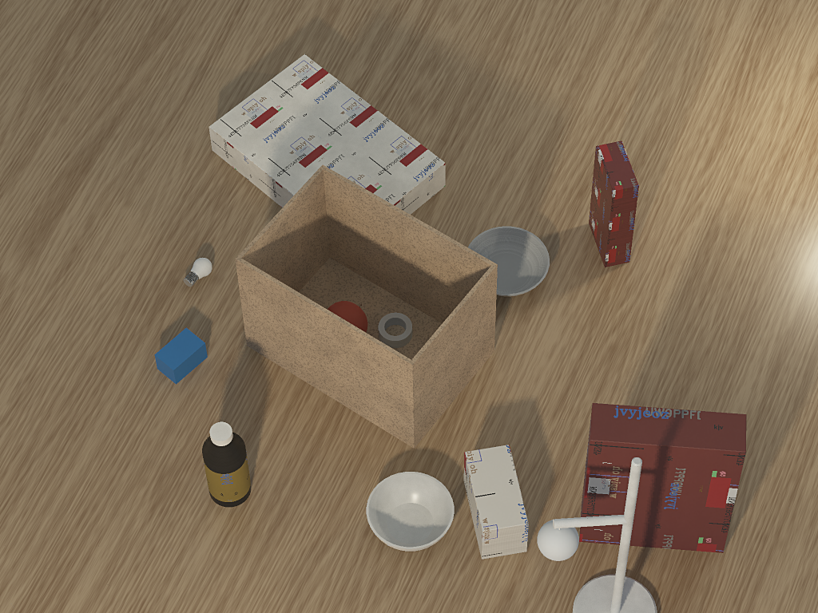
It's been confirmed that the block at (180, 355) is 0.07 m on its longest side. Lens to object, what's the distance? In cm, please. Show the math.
Real span ≈ 7.0 cm (as stated)
Endpoints: (161, 372), (200, 339)
Span in the image = √((200 − 161)² + (372 − 339)²) = 51 px
Focal length ≈ 2220 px
Depth = focal length × real span / span in the image = 2220 × 7.0 / 51 = 304.7 cm
